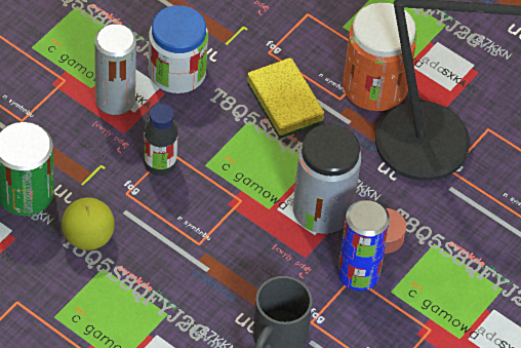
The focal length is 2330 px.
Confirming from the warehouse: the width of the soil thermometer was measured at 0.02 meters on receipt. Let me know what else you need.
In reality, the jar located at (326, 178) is 0.07 meters wide.
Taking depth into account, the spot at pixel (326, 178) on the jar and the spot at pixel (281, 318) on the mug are 0.18 meters apart.
